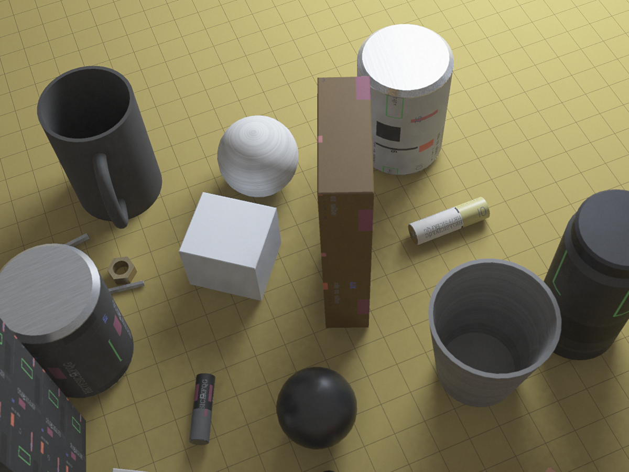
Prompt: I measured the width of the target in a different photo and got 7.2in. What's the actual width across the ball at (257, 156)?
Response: Roughly 2.6in

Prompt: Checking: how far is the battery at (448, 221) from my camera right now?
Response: Roughly 27.1in

